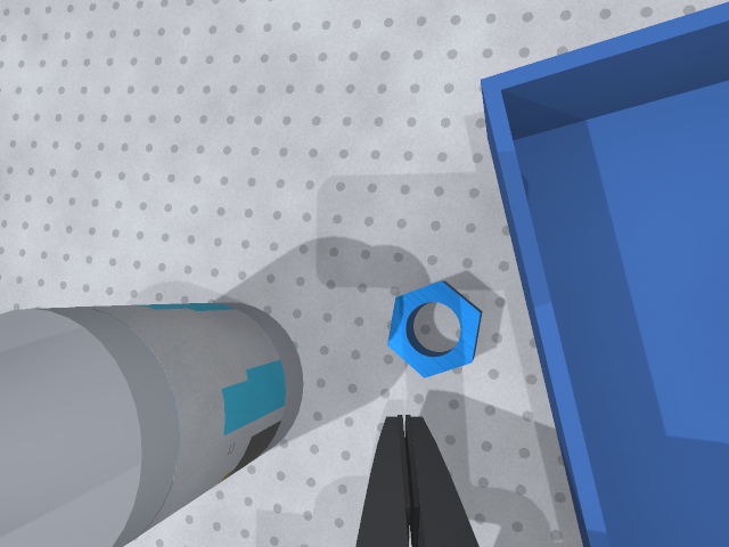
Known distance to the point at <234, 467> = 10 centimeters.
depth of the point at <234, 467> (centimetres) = 10
